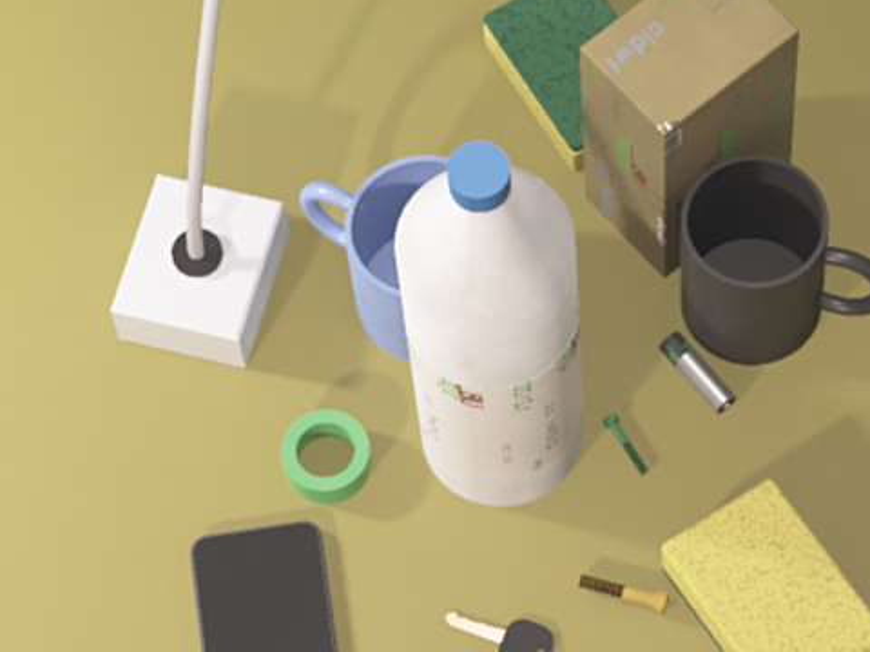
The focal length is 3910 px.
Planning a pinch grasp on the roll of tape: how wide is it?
roughly 0.05 m
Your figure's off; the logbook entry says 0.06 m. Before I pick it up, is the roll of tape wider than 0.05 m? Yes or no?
yes
